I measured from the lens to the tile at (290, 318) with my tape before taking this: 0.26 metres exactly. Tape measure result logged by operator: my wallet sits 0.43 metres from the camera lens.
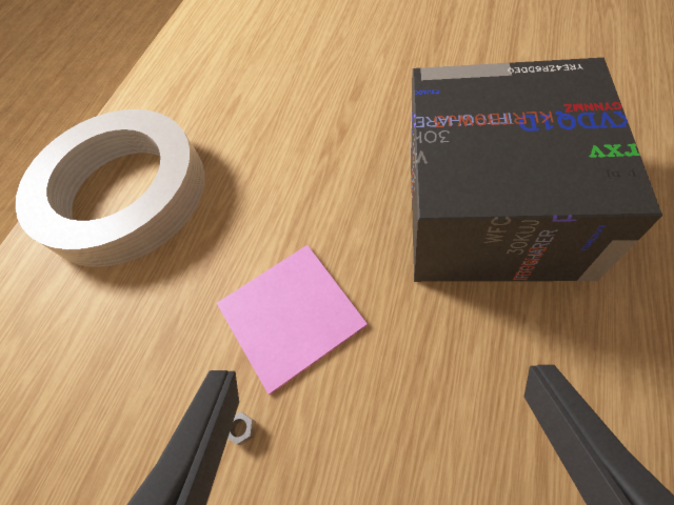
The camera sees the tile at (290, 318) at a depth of 0.26 metres.
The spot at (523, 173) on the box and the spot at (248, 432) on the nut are 0.198 metres apart.
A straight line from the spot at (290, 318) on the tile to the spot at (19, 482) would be 0.172 metres long.
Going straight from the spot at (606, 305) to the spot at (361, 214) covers 0.162 metres.
